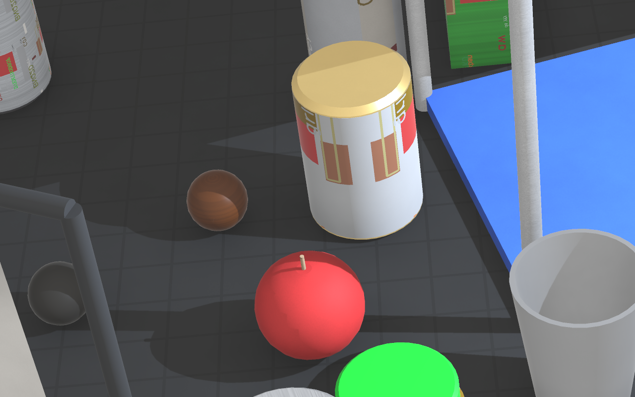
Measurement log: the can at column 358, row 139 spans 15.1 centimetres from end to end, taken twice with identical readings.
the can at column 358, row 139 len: 15.1 centimetres
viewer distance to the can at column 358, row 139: 136.9 centimetres
